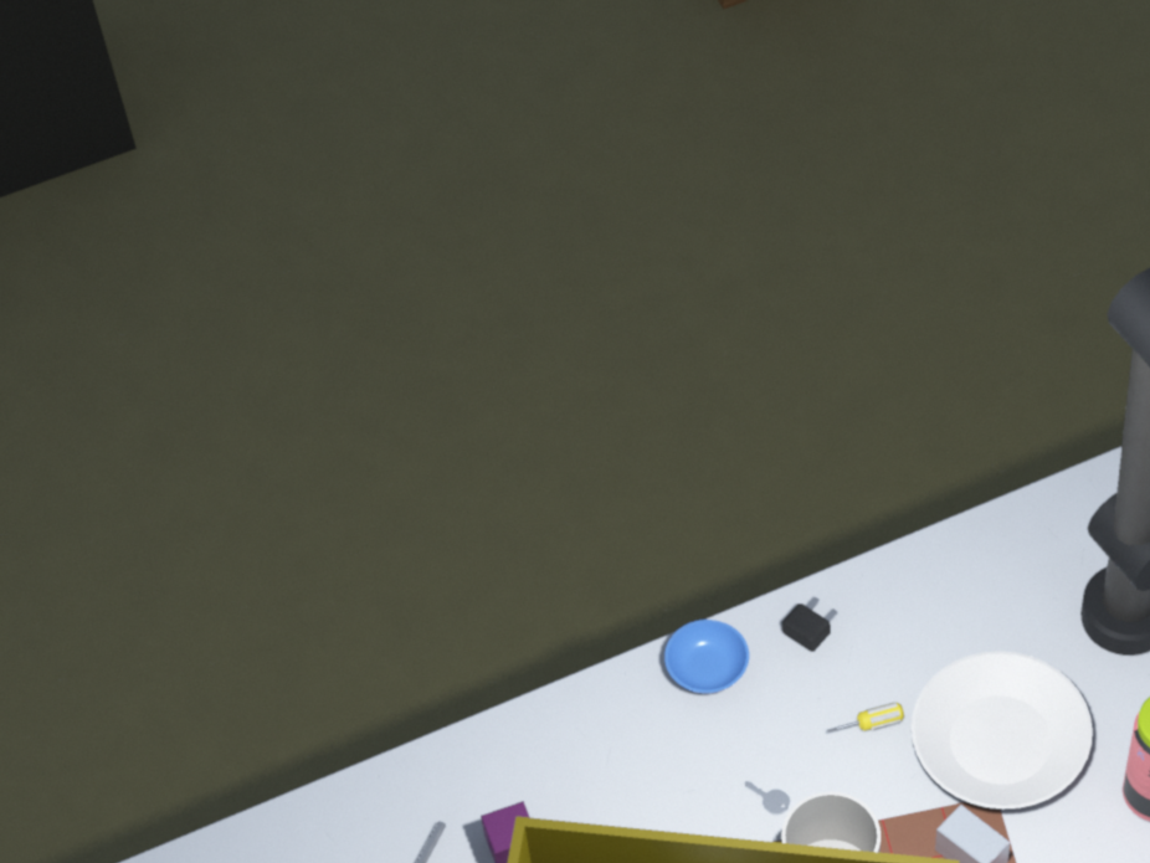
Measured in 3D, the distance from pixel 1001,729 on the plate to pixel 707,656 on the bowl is 0.9 feet.
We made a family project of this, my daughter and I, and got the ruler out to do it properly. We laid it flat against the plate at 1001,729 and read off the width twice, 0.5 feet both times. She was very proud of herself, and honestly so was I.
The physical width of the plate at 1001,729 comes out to 0.5 feet.
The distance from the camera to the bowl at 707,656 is 8.5 feet.
